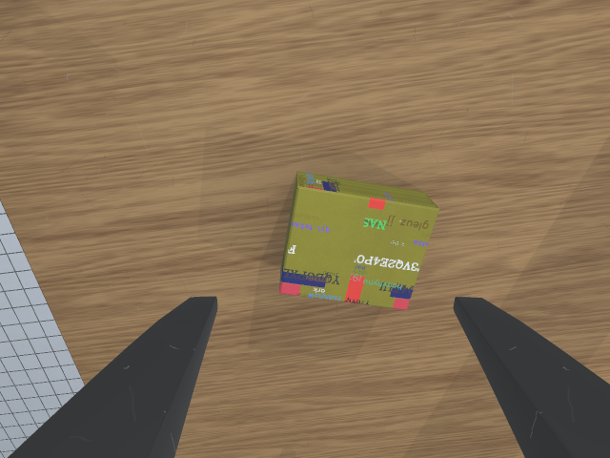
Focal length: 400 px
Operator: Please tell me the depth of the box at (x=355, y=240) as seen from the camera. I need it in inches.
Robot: 7.1 inches
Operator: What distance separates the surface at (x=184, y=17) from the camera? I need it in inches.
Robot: 6.5 inches
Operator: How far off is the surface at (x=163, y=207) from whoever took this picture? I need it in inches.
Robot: 7.7 inches
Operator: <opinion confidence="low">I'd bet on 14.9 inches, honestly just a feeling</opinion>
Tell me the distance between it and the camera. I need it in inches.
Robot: 7.7 inches
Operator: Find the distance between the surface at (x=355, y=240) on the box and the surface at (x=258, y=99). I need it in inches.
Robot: 3 inches
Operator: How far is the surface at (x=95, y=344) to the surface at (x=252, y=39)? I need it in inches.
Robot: 7.3 inches
